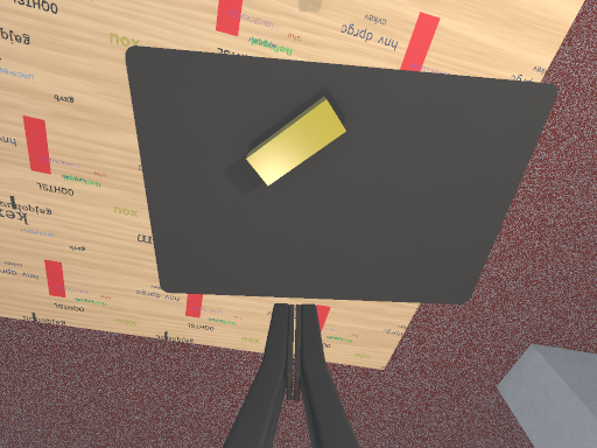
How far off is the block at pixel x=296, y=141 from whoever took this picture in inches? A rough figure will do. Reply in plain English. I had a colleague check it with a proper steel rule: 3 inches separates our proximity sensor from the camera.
The distance between the lens and the block at pixel x=296, y=141 is 14 inches.
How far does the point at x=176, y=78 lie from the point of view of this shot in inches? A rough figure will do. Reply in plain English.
Relative to the camera, the point at x=176, y=78 sits at a depth of 14 inches.
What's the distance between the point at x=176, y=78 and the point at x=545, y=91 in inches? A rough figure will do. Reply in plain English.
The Euclidean distance from the point at x=176, y=78 to the point at x=545, y=91 measures 17 inches.
